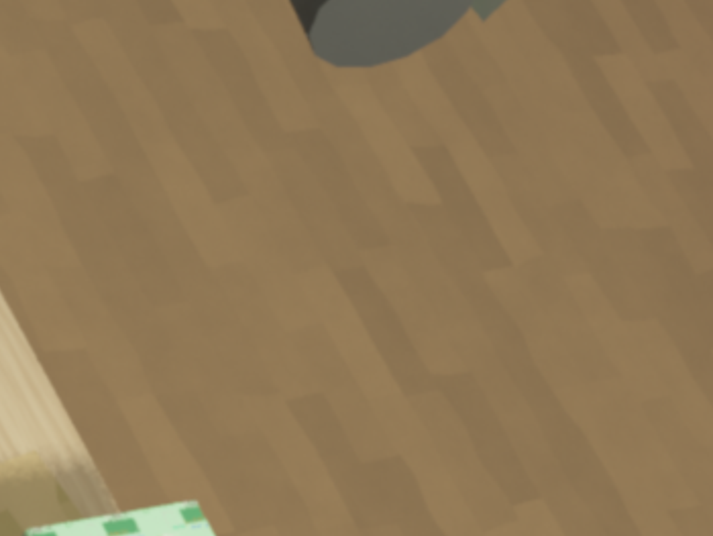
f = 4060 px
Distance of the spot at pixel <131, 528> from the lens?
Estimated at 2.39 meters.
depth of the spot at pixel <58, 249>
The camera is 3.85 meters from the spot at pixel <58, 249>.
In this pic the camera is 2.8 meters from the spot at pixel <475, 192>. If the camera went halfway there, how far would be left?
It works out to 1.4 meters.
